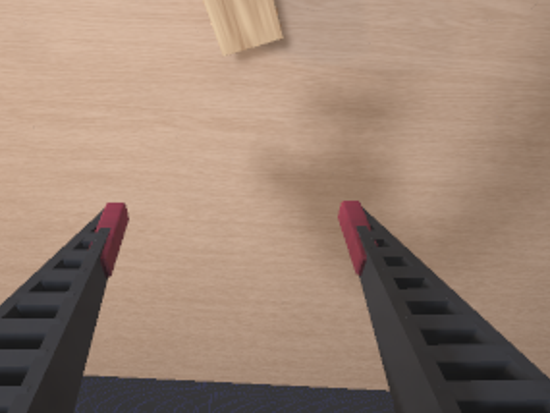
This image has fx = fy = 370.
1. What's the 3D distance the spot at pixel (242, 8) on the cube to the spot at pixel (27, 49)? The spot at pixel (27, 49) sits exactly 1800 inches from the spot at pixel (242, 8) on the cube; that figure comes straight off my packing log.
About 8.7 inches, going by the photo. Is 1800 inches a typo?
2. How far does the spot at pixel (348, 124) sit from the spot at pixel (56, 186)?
14.3 inches
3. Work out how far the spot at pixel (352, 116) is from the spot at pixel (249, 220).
7.7 inches
